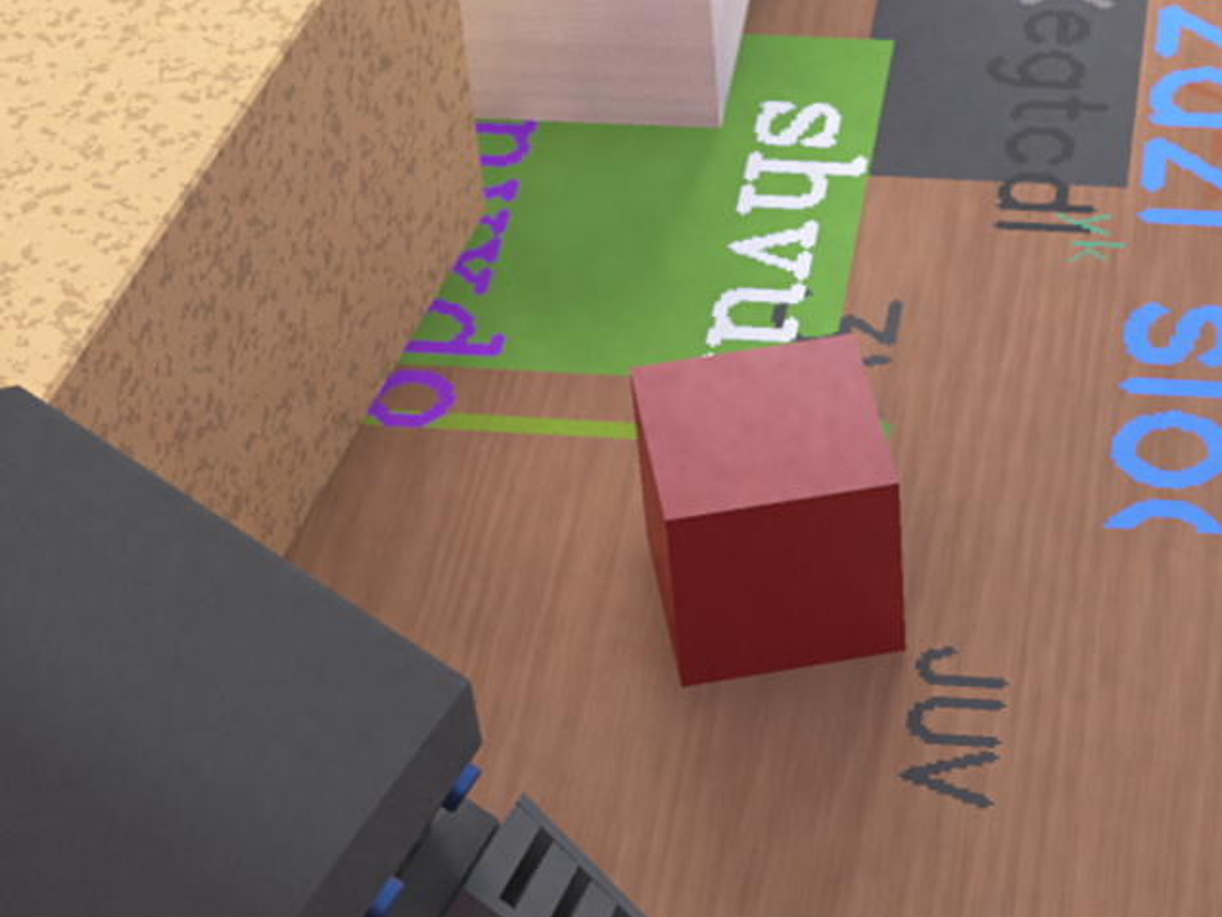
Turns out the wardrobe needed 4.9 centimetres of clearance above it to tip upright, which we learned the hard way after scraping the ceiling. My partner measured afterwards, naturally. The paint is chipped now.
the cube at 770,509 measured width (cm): 3.6
